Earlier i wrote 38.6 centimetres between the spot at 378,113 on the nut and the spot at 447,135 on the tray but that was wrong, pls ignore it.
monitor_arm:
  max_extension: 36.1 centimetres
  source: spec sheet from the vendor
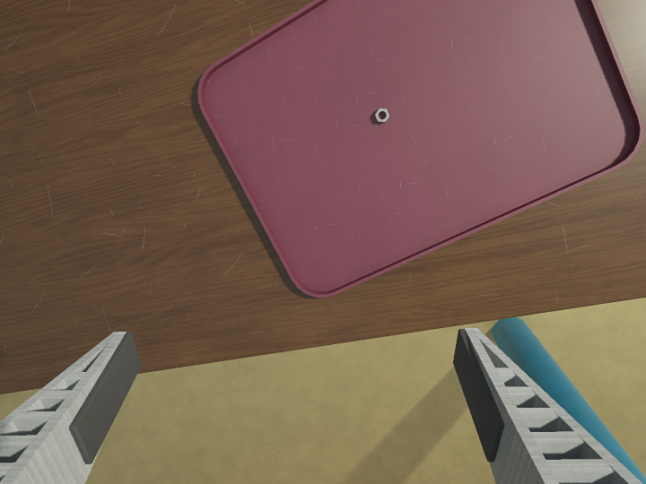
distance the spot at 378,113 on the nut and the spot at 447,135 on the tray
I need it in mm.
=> ~56 mm
